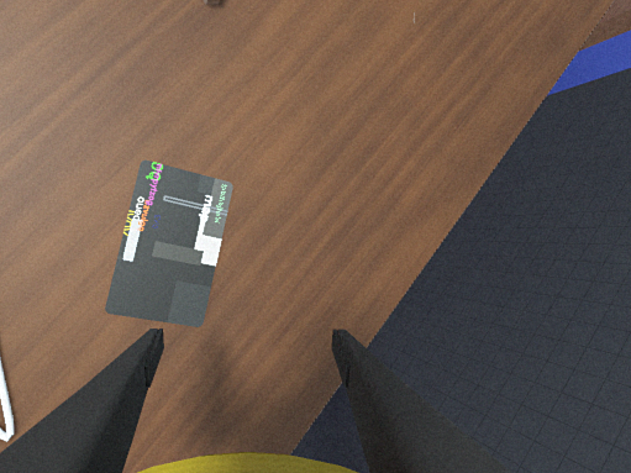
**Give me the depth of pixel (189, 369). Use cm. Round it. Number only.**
22

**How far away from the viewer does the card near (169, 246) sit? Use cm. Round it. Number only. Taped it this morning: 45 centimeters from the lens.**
45

